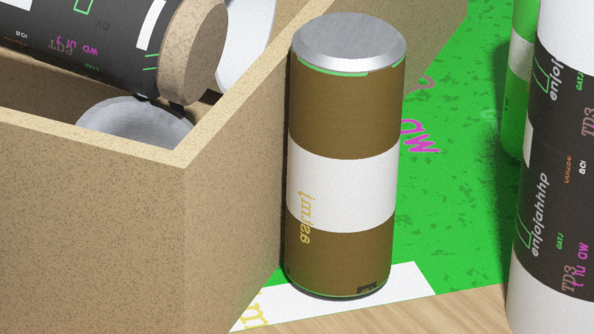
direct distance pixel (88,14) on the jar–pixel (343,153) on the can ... 15 centimeters
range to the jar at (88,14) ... 94.9 centimeters
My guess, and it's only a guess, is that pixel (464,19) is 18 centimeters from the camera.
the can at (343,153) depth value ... 89.7 centimeters
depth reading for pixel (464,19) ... 119.4 centimeters
